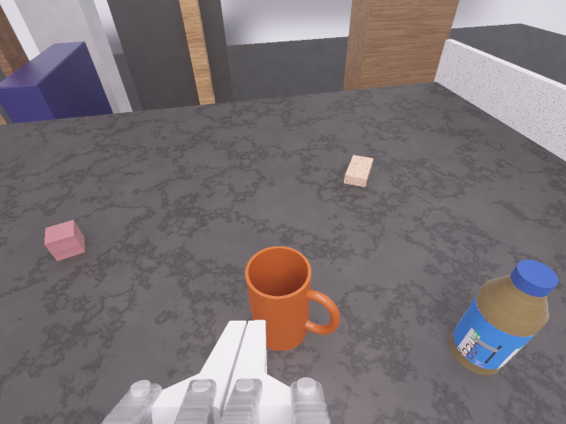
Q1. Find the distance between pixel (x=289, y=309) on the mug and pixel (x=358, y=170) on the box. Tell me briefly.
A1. I get 14.5 inches.

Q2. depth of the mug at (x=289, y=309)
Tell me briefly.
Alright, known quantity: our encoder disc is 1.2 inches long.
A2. That's 12.4 inches.

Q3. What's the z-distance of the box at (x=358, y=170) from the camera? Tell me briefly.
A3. 23.8 inches, roughly.

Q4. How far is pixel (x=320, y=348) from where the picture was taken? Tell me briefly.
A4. 14.5 inches, roughly.

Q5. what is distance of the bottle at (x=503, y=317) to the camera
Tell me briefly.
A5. About 11.2 inches.

